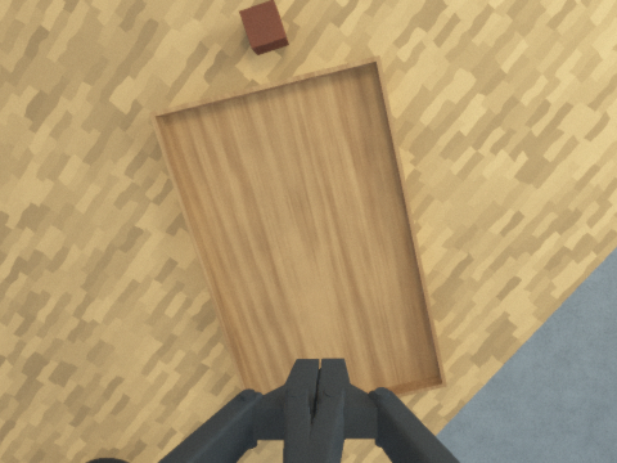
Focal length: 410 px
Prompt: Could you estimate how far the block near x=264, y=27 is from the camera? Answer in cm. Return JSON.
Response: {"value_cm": 31.1}

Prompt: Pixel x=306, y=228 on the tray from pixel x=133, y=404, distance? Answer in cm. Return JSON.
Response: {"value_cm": 24.6}

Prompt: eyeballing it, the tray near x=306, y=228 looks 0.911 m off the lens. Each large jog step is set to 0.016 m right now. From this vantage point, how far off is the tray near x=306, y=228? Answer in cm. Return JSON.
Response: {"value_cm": 36.8}

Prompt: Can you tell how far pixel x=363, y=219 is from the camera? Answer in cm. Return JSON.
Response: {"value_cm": 36.4}

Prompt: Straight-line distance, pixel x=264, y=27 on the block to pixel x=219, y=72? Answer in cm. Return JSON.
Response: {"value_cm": 5.7}

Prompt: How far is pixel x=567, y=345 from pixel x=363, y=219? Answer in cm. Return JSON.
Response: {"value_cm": 104.2}

